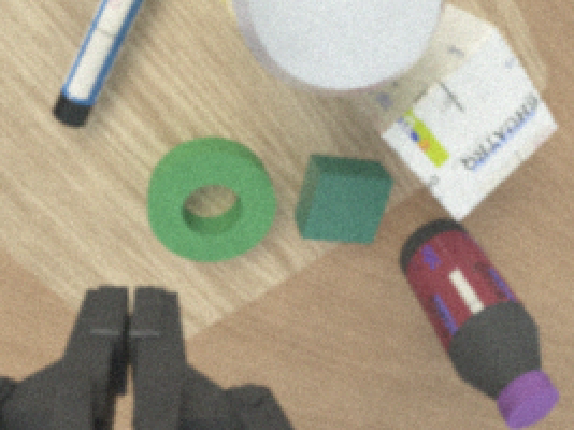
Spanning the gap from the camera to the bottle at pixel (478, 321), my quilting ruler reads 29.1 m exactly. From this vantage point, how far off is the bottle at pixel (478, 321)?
It looks closer to 29.1 cm, so I'd double-check that 29.1 m.
